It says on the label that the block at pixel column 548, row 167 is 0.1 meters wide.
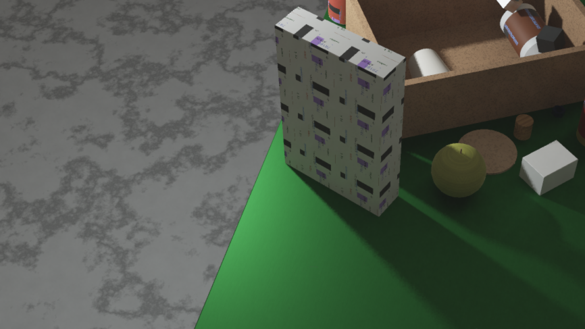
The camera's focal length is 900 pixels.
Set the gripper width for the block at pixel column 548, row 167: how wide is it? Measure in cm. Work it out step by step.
Real size = 10.0 cm, as given
No estimate is needed, so the answer is 10.0 cm.
